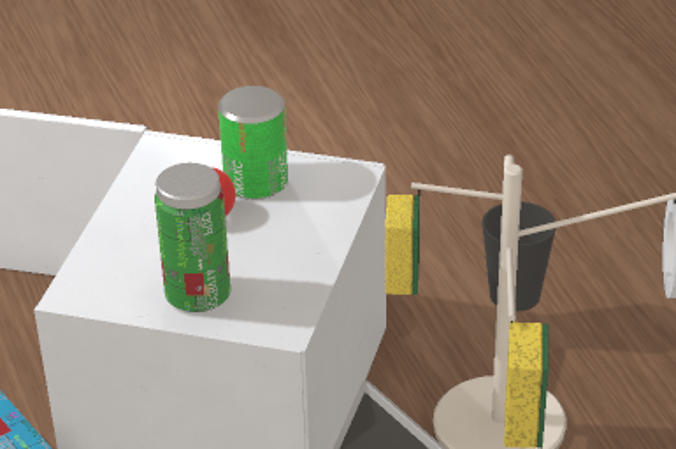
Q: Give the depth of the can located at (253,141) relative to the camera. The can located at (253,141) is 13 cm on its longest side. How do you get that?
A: Actual span ≈ 13.0 cm (given)
Opposite edges: (249, 86), (258, 199)
Apparent span = √((258 − 249)² + (199 − 86)²) = 113 px
Focal length ≈ 1840 px
Depth = focal length × actual span ÷ apparent span = 1840 × 13.0 ÷ 113 = 211.7 cm
